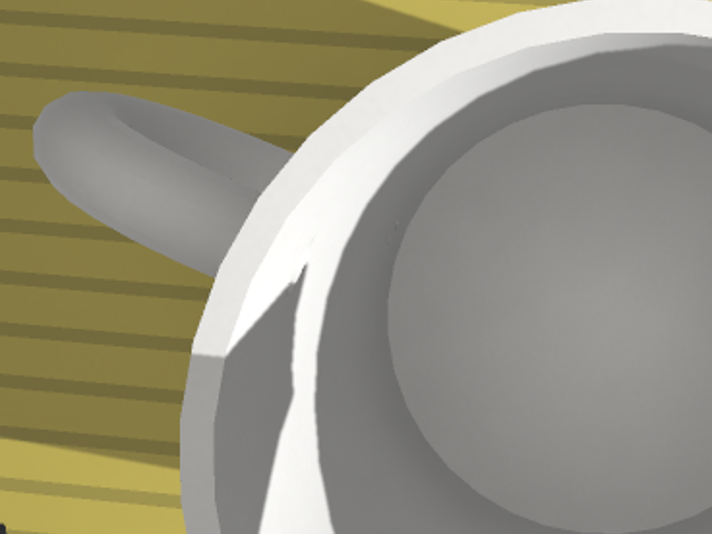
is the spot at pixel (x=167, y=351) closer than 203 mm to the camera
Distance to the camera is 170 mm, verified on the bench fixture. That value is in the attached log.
Yes.
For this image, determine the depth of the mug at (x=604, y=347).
157 mm.
